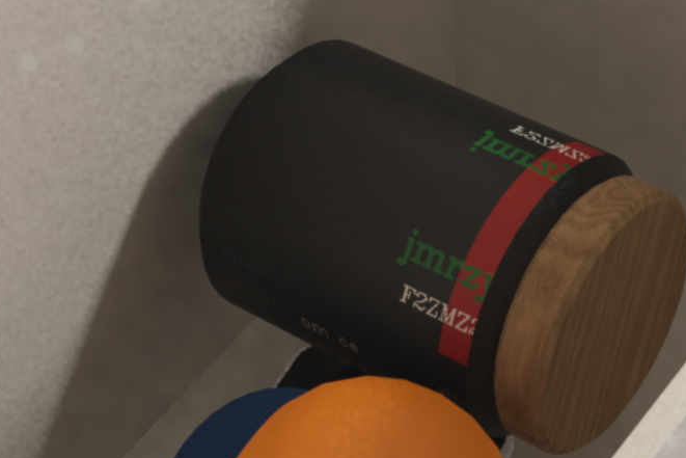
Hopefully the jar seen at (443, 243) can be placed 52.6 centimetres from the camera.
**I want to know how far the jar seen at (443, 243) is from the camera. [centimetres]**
The depth is 51.5 centimetres.

